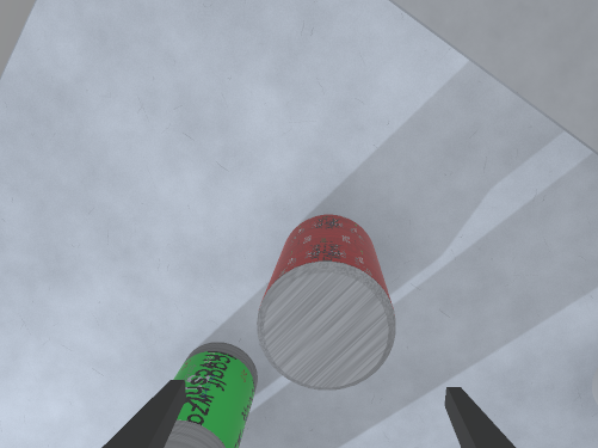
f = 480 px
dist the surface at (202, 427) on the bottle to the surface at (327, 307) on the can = 4.3 inches
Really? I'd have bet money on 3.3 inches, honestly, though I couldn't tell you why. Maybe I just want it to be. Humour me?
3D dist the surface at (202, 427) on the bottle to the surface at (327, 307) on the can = 4.3 inches
